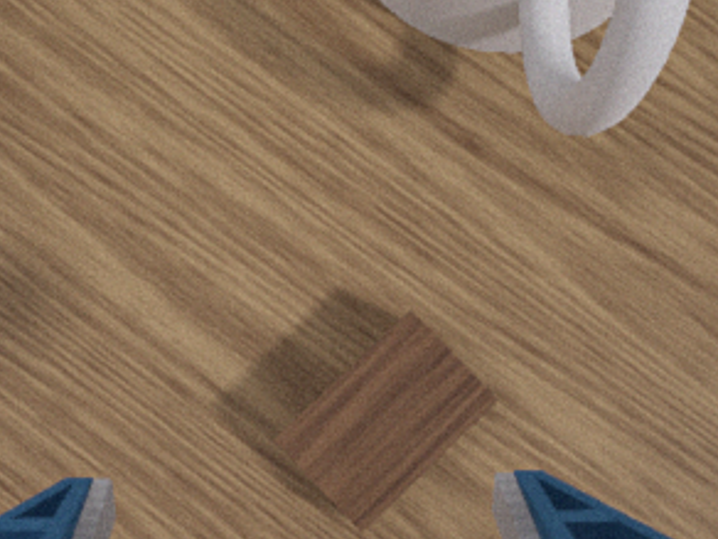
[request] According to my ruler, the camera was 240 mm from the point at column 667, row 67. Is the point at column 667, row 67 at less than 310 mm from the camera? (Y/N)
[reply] Y
